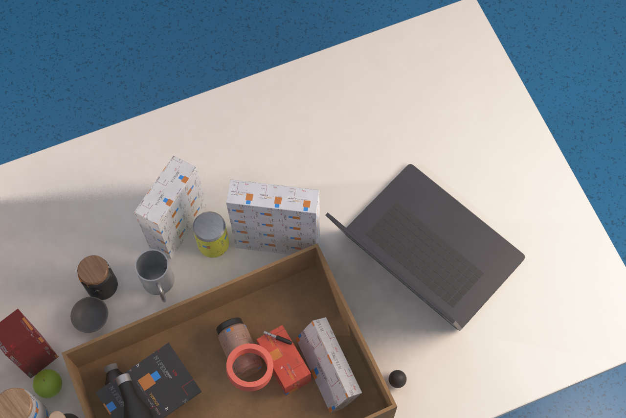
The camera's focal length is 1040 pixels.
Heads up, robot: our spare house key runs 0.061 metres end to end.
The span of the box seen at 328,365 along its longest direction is 0.19 metres.
